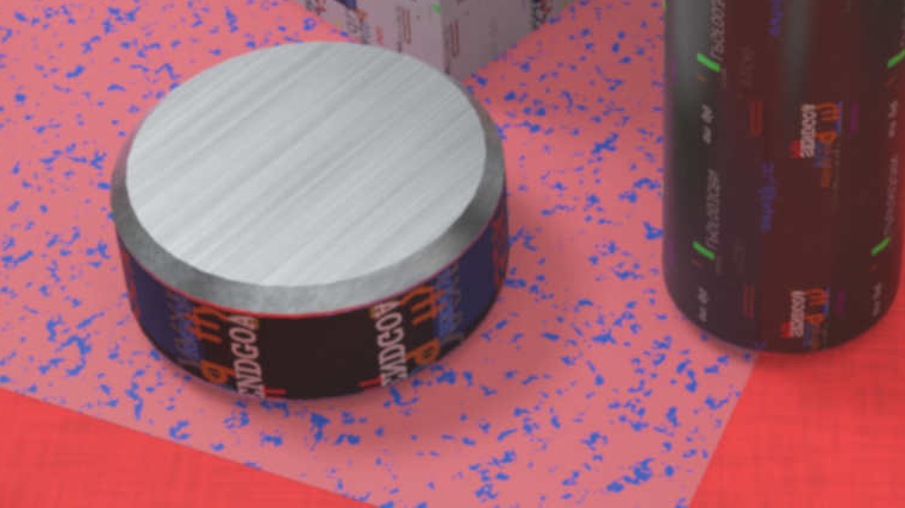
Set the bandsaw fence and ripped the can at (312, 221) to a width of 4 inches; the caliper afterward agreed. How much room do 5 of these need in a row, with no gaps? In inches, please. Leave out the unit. 20
